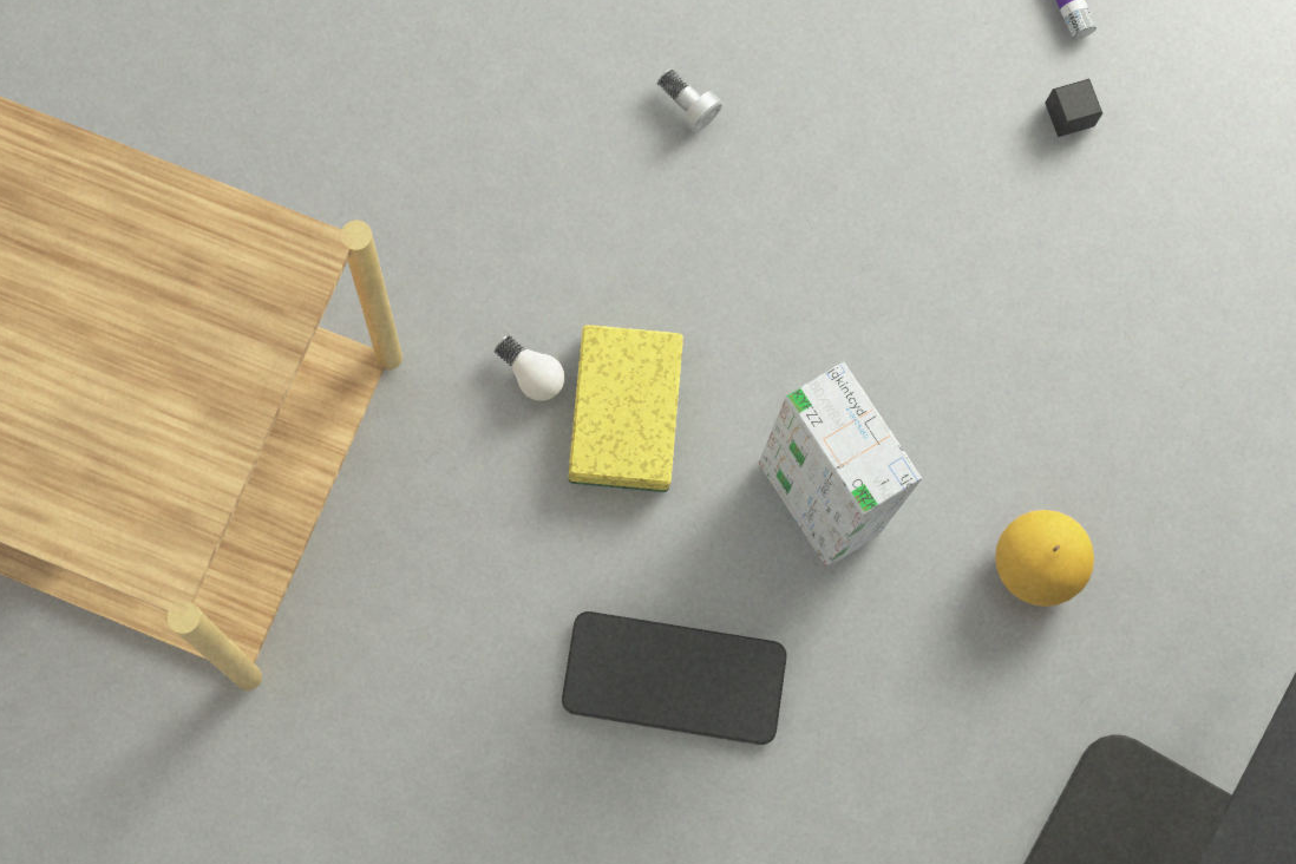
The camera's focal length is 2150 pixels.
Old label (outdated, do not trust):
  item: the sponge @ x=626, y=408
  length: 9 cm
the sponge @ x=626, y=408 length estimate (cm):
11
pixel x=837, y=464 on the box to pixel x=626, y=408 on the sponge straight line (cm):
21
